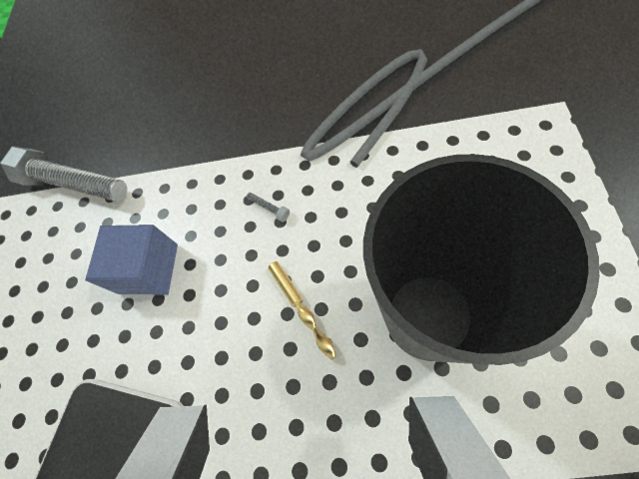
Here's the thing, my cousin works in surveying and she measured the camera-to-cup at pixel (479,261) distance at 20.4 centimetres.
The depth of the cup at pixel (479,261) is 20.4 centimetres.
